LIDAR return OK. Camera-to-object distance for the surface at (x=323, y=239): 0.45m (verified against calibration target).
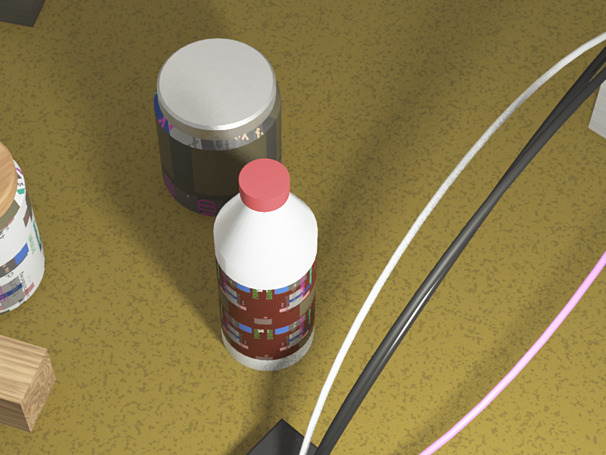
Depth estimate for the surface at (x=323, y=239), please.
0.45m
